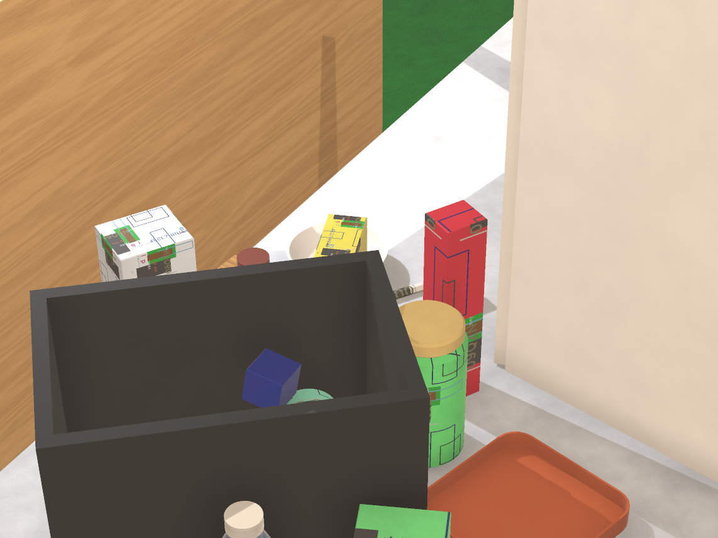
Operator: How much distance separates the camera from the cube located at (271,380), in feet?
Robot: 4.4 ft
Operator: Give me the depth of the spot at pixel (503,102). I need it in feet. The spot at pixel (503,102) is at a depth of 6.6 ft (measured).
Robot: 6.6 ft
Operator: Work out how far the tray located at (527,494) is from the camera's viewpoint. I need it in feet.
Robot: 4.7 ft
